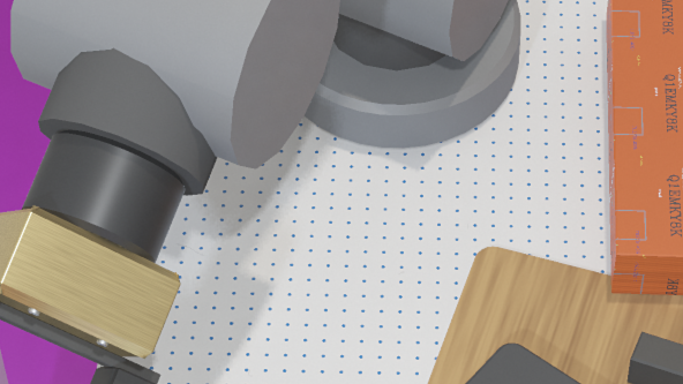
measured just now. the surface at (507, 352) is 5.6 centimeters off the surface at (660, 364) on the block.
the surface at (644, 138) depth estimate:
89.9 centimeters
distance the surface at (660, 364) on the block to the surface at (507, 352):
5.6 centimeters
